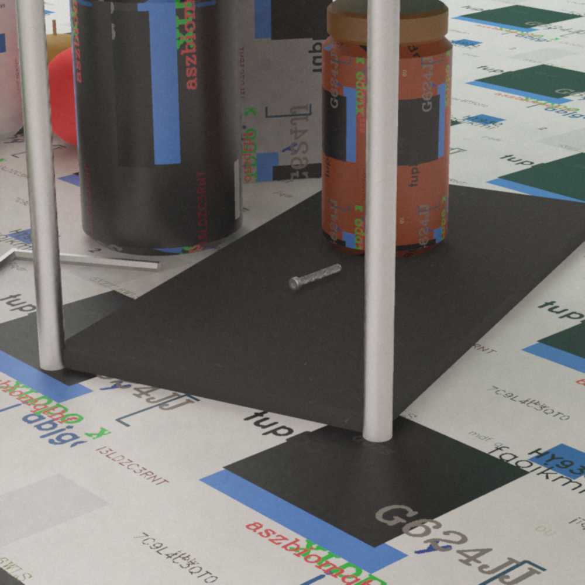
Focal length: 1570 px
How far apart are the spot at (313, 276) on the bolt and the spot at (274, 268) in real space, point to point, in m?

0.03

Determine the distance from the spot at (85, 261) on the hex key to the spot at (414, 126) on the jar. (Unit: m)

0.18

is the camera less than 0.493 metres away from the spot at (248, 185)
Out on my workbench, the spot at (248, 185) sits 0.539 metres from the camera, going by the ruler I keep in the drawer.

no

